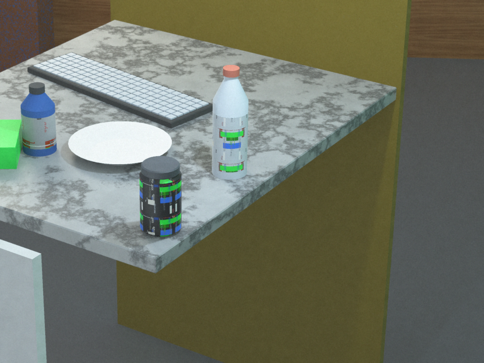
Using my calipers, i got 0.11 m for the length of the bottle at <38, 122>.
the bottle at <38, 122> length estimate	0.11 m
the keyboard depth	2.24 m
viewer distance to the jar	1.78 m
